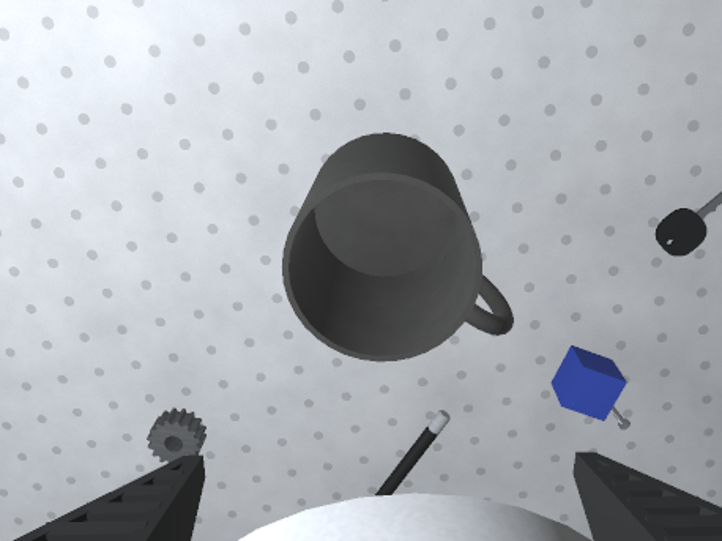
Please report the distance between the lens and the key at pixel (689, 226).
39.8 centimeters
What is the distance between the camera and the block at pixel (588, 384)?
40.8 centimeters
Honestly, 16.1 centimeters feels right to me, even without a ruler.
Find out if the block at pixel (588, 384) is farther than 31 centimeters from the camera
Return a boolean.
True
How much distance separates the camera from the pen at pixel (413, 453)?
45.5 centimeters
